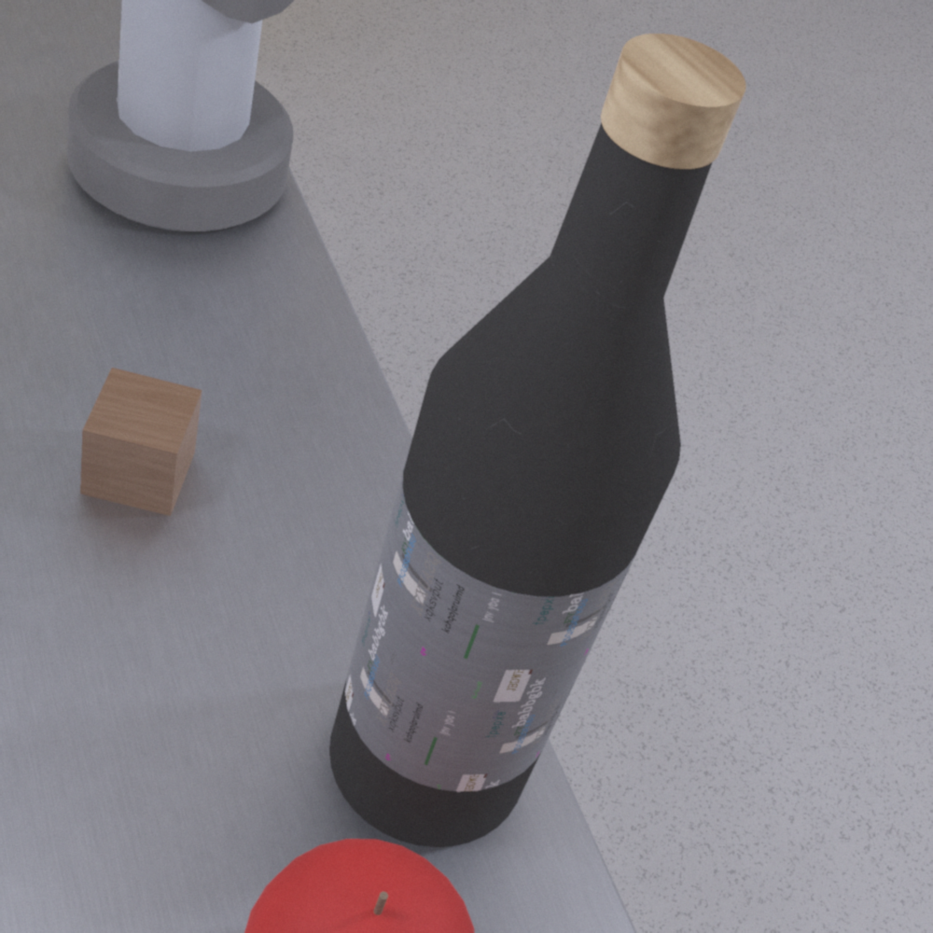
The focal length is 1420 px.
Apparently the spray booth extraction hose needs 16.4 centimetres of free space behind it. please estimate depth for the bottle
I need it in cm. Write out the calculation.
Physical size ≈ 7.3 cm
Endpoints: (422, 405), (673, 475)
Size in the image = √((673 - 422)² + (475 - 405)²) = 261 px
Distance from the camera = focal length × physical size / size in the image = 1420 × 7.3 / 261 = 39.7 cm
